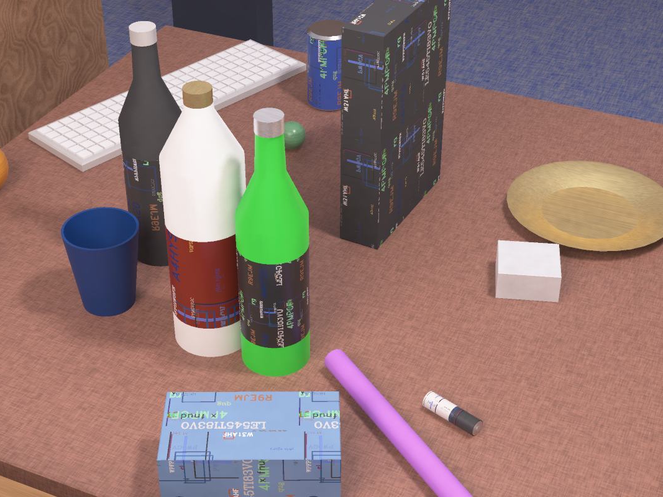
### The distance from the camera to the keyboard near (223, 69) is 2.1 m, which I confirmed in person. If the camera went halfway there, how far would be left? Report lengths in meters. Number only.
1.05

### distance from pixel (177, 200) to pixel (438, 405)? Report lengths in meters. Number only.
0.38

